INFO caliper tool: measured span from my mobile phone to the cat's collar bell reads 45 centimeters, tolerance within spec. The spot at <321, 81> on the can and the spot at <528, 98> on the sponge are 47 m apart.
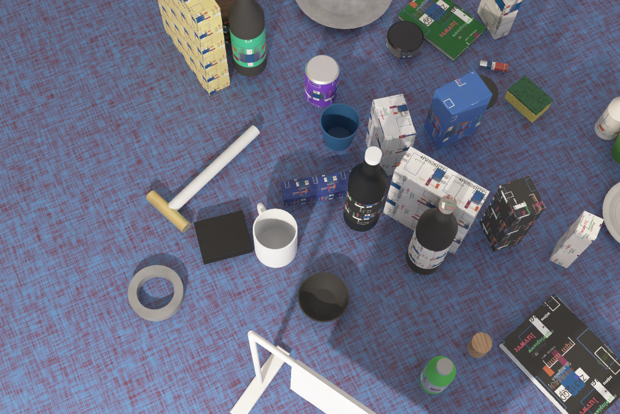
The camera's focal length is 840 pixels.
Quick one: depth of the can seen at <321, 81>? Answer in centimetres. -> I'd estimate 180 centimeters.
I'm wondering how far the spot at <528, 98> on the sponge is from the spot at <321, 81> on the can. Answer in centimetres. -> About 47 centimeters, going by the photo. Is 47 m a typo?
